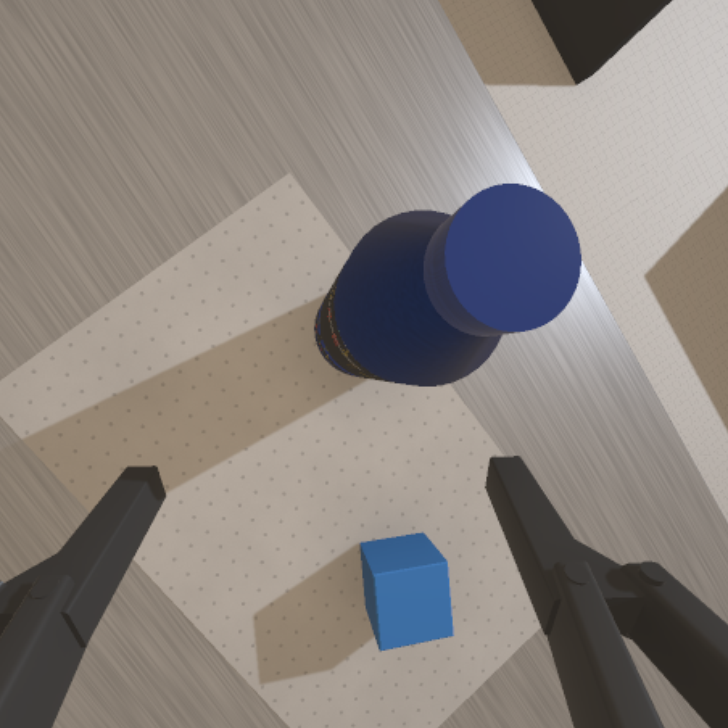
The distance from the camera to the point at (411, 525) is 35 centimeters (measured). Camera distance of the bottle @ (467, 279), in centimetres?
11.2 centimeters
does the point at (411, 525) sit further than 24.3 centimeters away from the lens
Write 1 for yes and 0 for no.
1
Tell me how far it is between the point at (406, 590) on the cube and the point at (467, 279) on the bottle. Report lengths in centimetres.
25.6 centimeters
